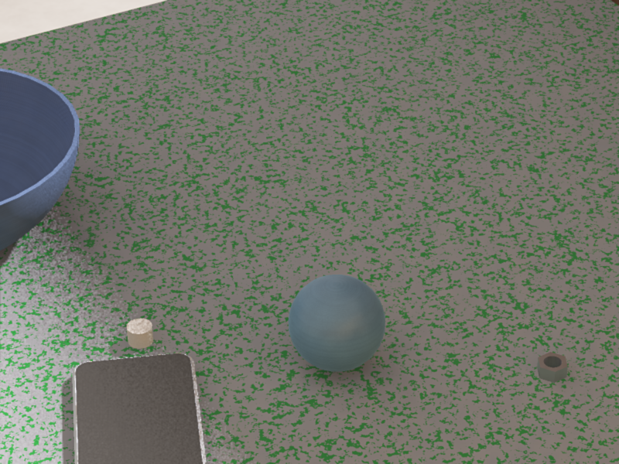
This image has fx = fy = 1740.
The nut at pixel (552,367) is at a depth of 1.01 m.
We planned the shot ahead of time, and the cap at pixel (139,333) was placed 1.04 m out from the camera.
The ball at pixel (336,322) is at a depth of 0.99 m.
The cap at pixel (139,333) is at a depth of 1.04 m.
